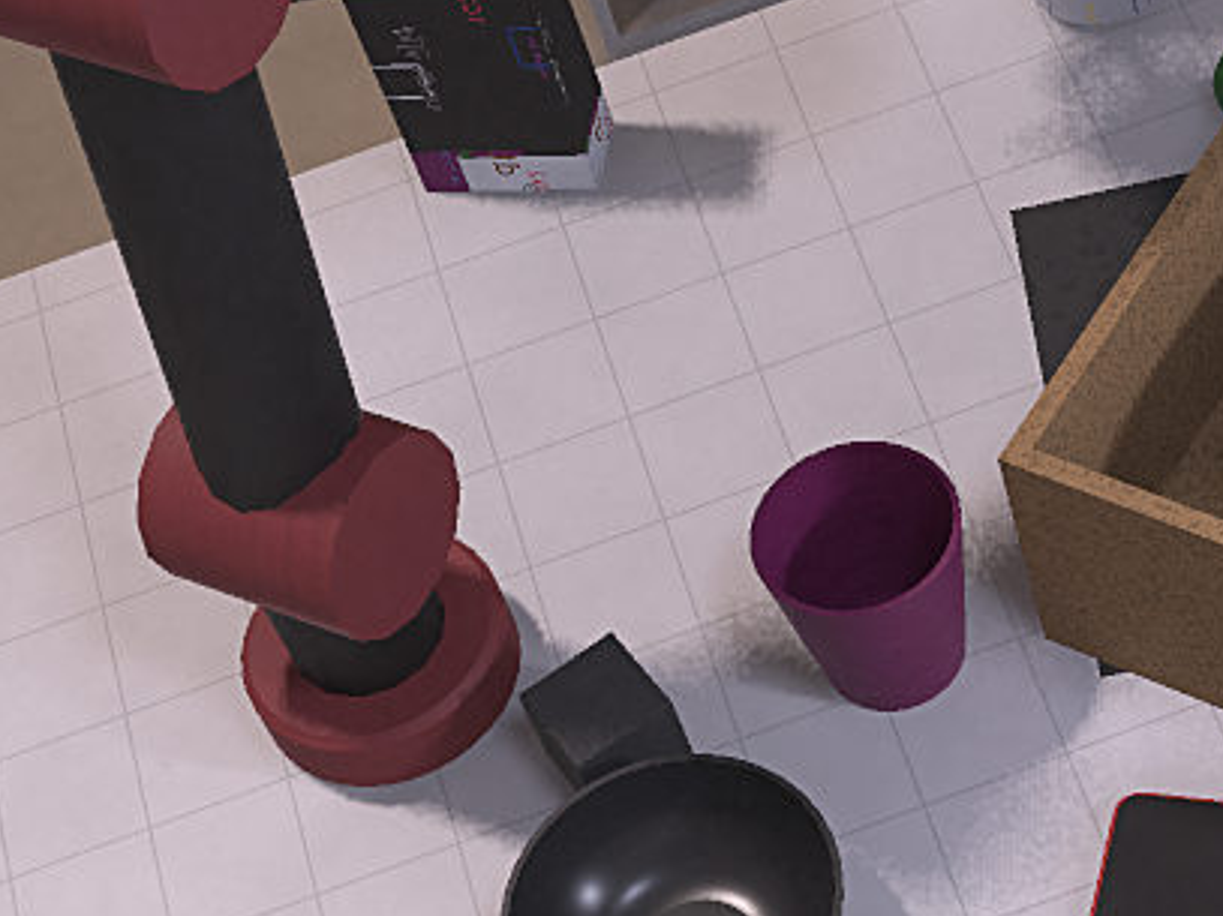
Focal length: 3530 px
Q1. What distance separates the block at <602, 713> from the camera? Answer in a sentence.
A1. It's roughly 1.35 meters from the lens.

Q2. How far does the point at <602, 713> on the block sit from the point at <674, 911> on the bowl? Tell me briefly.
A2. Close to 0.08 meters.

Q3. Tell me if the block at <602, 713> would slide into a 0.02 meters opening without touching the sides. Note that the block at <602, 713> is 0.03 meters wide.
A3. Nope

